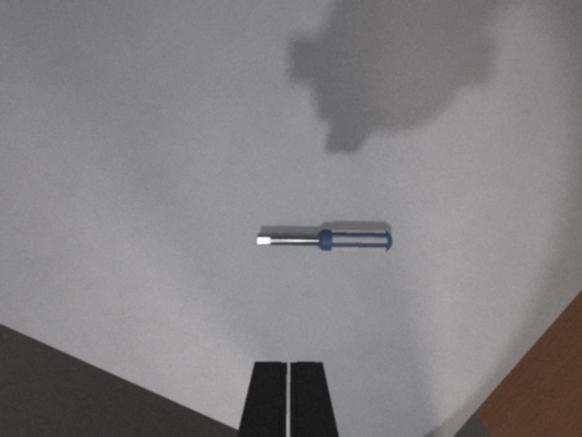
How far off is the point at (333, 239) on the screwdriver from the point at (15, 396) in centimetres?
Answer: 176.9 cm
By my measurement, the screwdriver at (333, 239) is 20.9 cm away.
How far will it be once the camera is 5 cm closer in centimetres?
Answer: It works out to 15.9 cm.
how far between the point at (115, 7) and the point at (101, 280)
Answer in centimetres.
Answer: It comes to 20.5 cm.
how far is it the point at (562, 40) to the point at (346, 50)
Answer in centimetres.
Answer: I get 14.7 cm.
